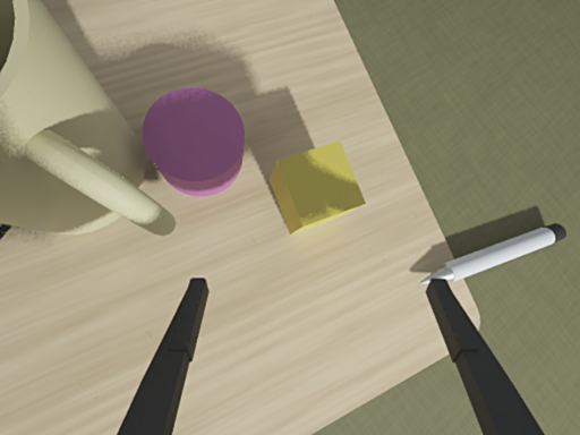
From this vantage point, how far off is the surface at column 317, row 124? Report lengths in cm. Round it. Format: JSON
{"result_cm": 20}
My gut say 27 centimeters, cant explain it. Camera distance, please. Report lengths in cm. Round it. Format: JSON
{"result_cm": 20}
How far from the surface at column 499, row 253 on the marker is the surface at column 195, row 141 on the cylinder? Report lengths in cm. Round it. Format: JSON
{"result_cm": 19}
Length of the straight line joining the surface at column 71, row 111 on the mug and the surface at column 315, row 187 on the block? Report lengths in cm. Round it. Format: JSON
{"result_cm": 10}
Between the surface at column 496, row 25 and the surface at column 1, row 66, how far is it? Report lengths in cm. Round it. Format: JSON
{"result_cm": 31}
